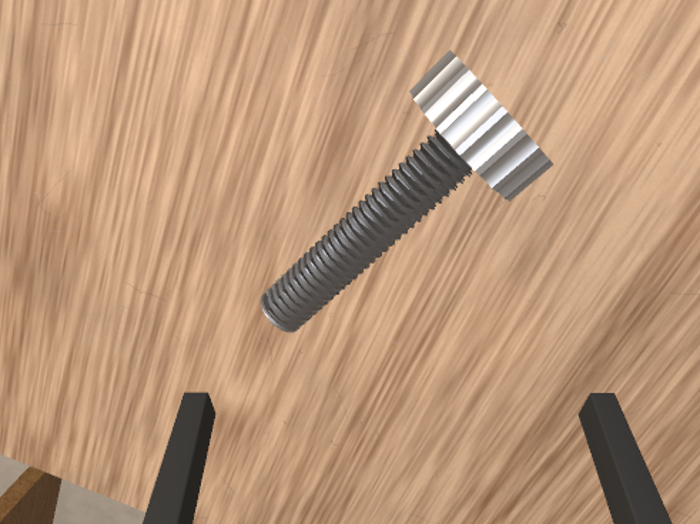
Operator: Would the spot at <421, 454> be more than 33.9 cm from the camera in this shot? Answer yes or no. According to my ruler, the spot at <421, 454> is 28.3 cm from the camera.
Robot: no
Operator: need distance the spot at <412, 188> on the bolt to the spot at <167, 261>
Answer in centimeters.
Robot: ~13.3 cm
